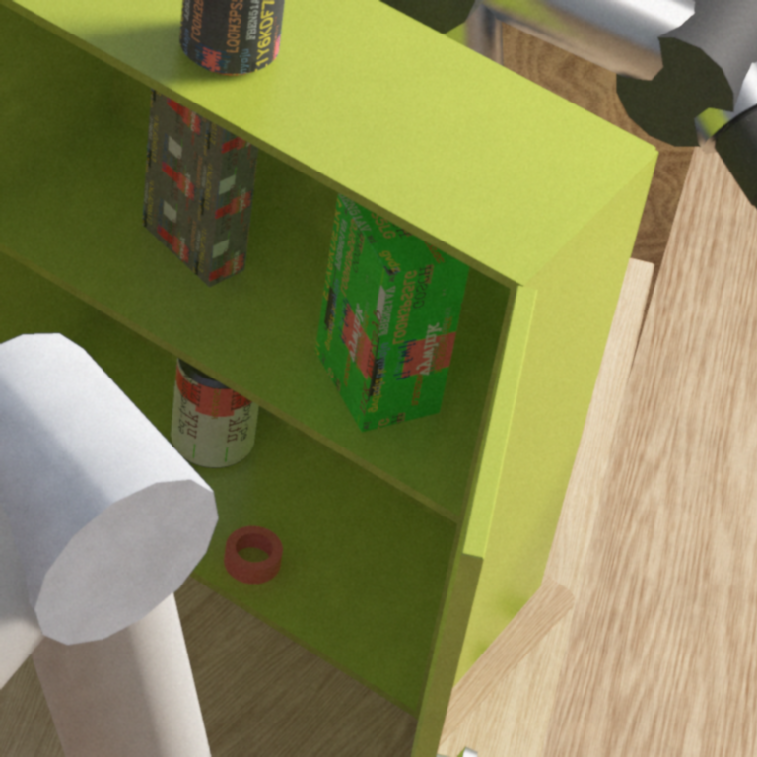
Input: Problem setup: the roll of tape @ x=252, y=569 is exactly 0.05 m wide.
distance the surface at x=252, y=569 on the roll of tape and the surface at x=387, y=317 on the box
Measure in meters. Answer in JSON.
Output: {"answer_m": 0.37}
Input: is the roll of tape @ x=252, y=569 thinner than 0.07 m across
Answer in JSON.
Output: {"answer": true}
